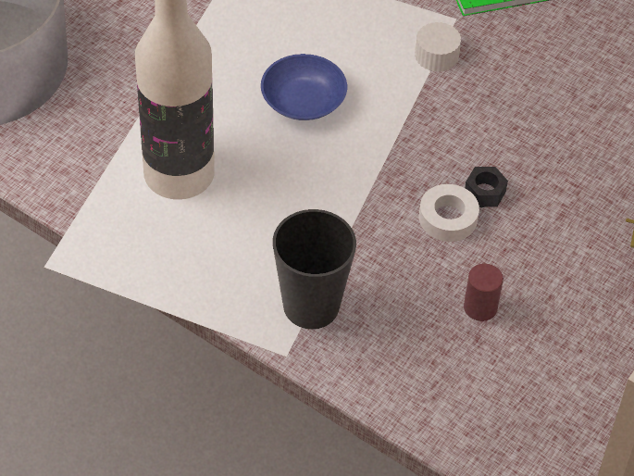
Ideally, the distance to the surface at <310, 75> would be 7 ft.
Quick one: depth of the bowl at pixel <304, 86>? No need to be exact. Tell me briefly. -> 6 ft, roughly.
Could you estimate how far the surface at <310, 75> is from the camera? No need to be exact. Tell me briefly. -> 6 ft from the camera.
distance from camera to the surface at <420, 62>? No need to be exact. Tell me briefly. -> 6 ft from the camera.
